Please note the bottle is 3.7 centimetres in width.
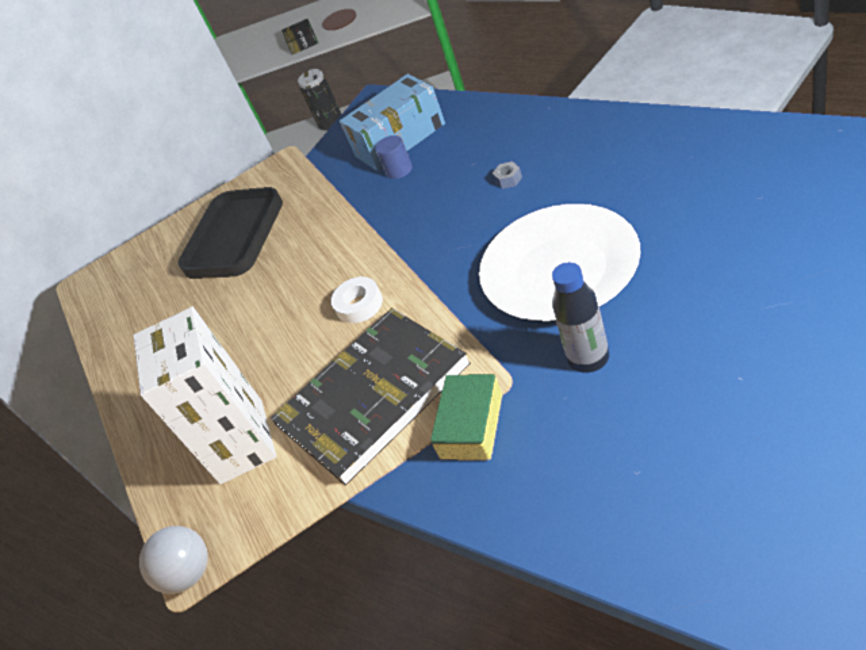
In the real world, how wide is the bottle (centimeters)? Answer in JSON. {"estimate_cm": 3.7}
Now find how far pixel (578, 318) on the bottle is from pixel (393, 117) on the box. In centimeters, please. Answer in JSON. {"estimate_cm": 43.6}
